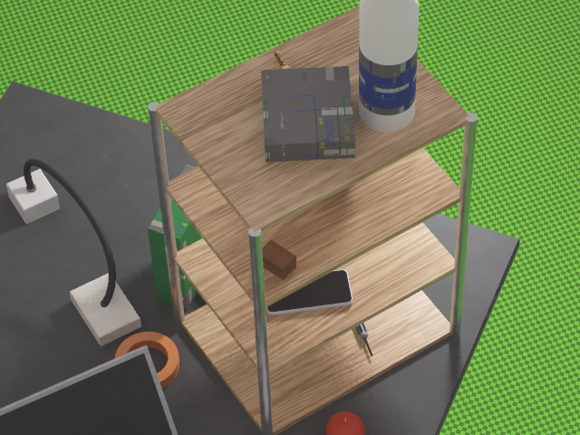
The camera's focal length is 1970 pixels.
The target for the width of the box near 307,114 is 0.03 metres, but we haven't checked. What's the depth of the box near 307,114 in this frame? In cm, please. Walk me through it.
True size ≈ 13.5 cm
Endpoints: (264, 116), (352, 111)
Size in the image = sqrt((352 - 264)^2 + (116 - 111)^2) = 88 px
Distance from the camera = focal length * true size / size in the image = 1970 * 13.5 / 88 = 302.2 cm
